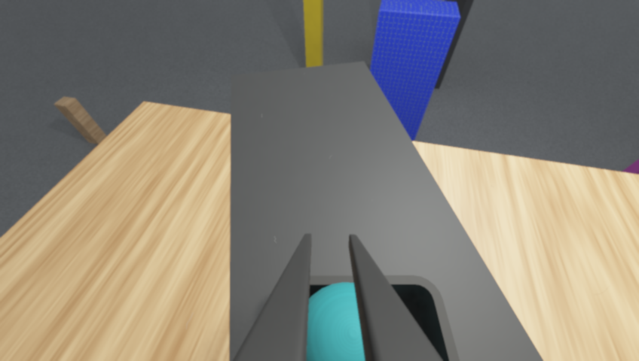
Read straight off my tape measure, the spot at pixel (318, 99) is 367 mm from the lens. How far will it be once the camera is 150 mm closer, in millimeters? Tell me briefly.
That comes to 217 mm.
